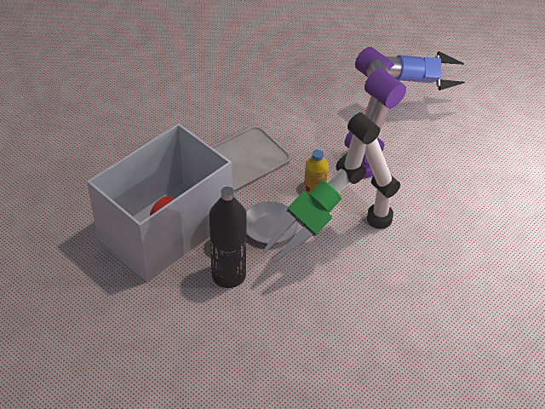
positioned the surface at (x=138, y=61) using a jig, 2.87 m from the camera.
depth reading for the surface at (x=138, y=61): 2.87 m
